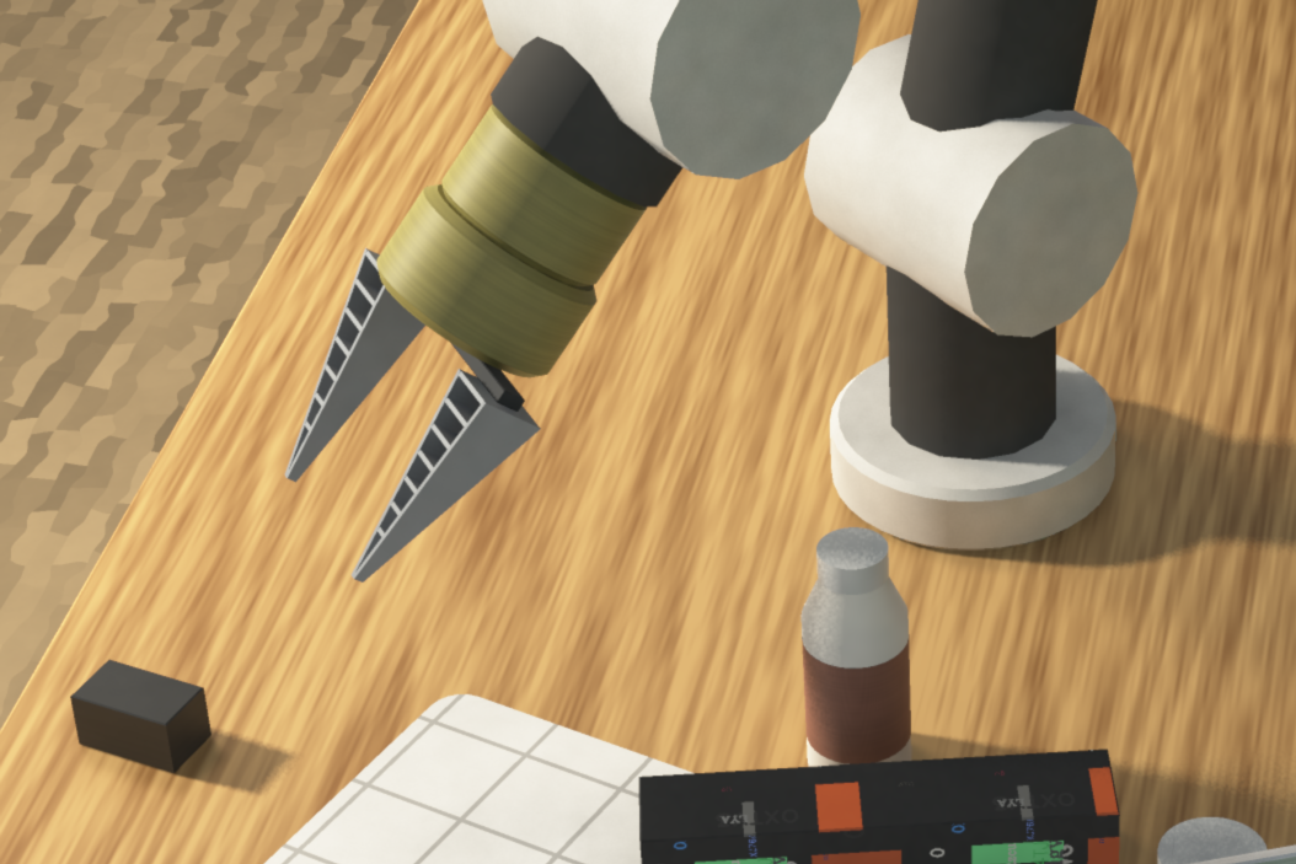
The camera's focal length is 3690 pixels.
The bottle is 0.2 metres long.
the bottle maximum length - 0.2 metres
